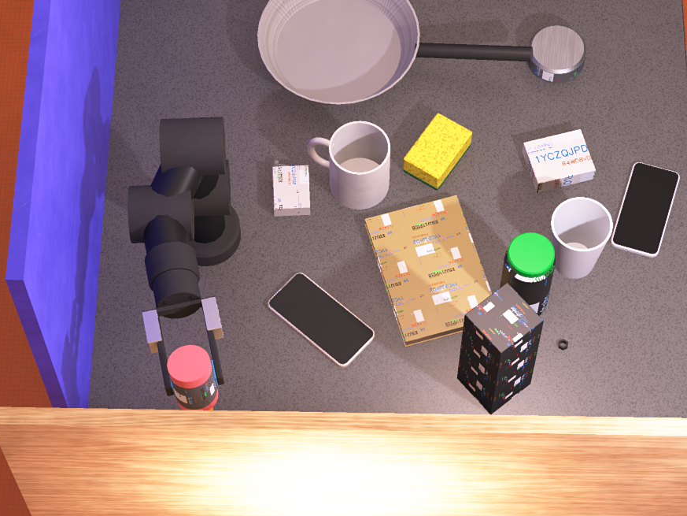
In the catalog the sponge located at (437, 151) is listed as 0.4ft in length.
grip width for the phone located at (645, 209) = 0.3ft
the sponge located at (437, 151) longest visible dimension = 0.4ft
